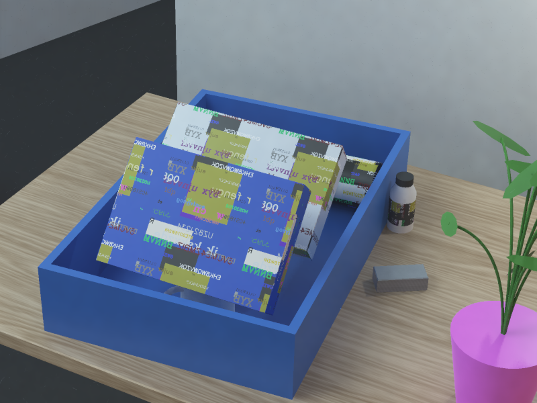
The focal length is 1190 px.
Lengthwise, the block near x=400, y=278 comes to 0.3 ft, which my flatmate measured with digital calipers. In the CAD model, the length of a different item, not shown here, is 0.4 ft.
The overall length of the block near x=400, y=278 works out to 0.3 ft.
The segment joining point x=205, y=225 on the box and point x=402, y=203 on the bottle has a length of 1.5 ft.
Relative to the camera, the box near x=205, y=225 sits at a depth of 5.9 ft.
